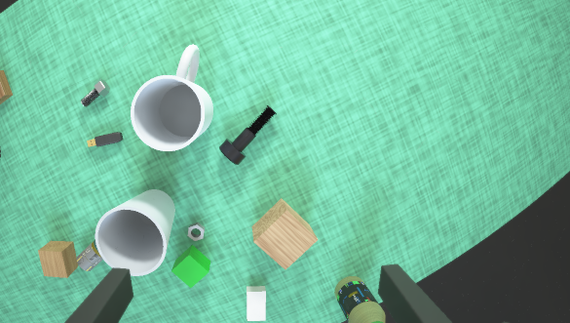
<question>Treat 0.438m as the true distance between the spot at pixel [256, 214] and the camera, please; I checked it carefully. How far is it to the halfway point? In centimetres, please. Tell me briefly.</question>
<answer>That comes to 21.9 cm.</answer>
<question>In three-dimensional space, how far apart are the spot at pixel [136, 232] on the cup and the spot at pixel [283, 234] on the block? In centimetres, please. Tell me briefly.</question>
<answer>It comes to 17 cm.</answer>
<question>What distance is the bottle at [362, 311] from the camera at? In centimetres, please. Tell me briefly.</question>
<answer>38.7 cm.</answer>
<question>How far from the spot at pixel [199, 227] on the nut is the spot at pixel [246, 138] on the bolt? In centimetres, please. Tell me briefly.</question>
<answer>It comes to 12.5 cm.</answer>
